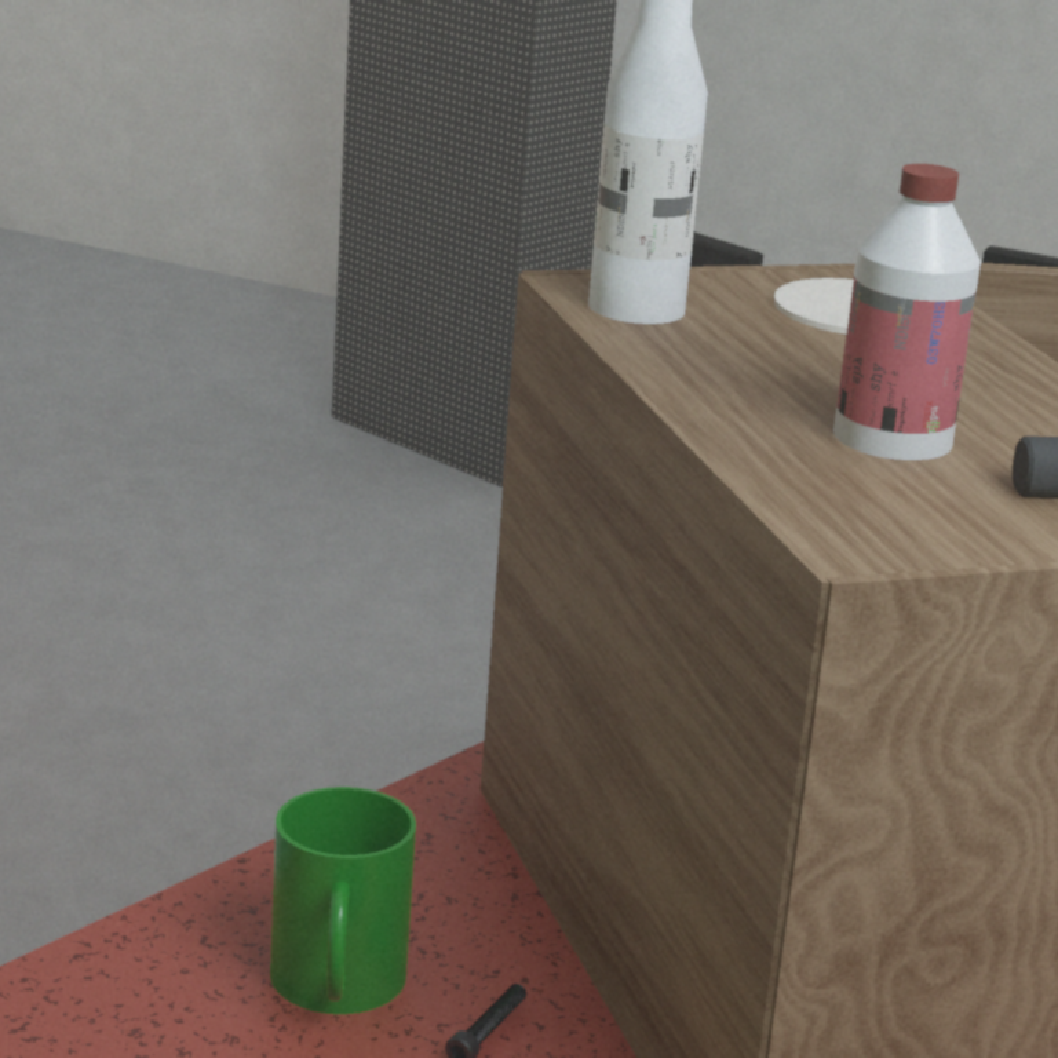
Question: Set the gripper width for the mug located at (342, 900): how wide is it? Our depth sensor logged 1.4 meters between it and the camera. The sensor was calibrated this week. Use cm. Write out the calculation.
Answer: Distance from the camera = 140.0 cm (given)
Edge pixels: (272, 897), (411, 902)
Span in the image = √((411 − 272)² + (902 − 897)²) = 139 px
Focal length ≈ 2400 px
Actual span = distance from the camera × span in the image / focal length = 140.0 × 139 / 2400 = 8.1 cm
